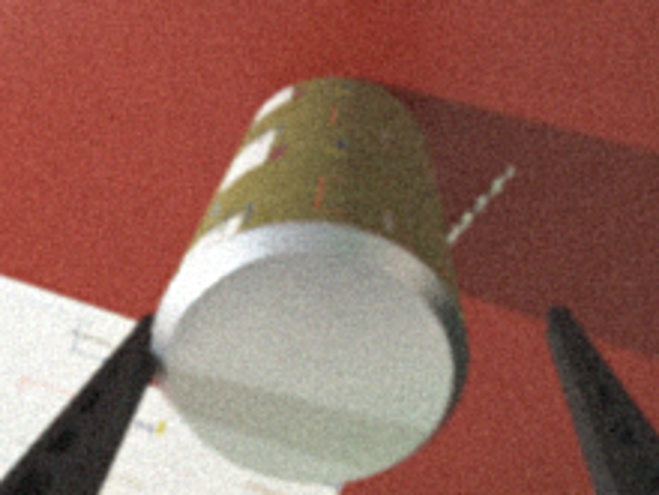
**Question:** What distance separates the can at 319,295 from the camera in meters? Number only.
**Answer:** 0.139

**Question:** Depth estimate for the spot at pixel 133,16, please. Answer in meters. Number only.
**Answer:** 0.237

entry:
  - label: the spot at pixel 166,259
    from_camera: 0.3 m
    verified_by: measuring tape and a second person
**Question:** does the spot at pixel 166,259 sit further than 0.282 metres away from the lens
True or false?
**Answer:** True

